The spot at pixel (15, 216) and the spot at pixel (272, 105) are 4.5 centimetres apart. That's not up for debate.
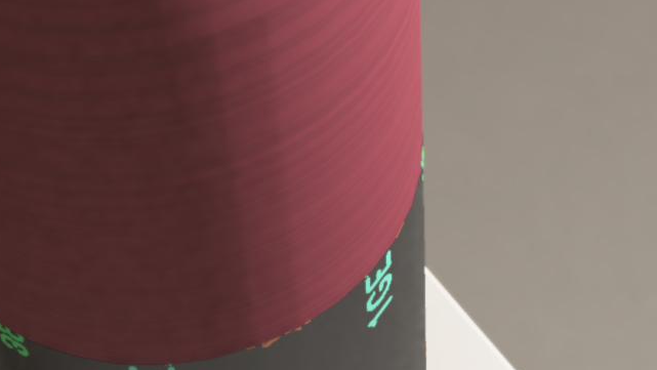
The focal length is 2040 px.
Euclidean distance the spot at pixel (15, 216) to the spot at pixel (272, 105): 4.5 centimetres.
